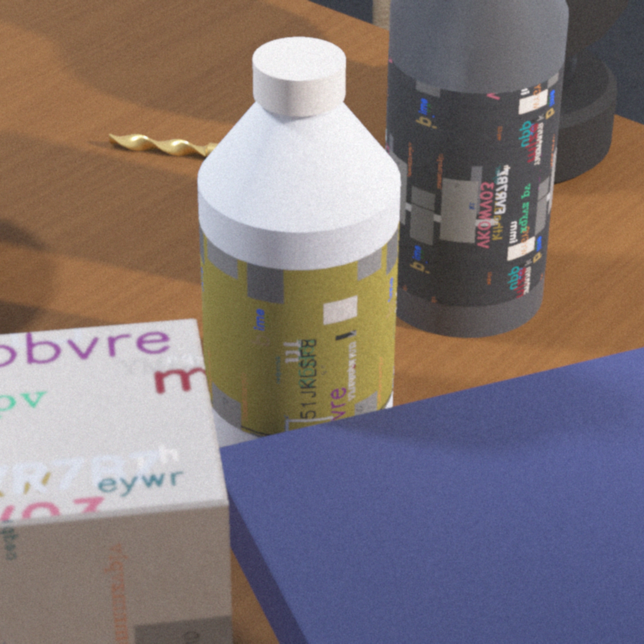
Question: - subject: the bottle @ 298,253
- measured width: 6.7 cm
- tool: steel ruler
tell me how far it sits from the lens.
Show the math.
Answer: Actual span = 6.7 cm (as stated)
Edge pixels: (199, 244), (398, 238)
Apparent span = sqrt((398 - 199)^2 + (244 - 238)^2) = 199 px
Focal length ≈ 1860 px
Depth = focal length * actual span / apparent span = 1860 * 6.7 / 199 = 62.6 cm
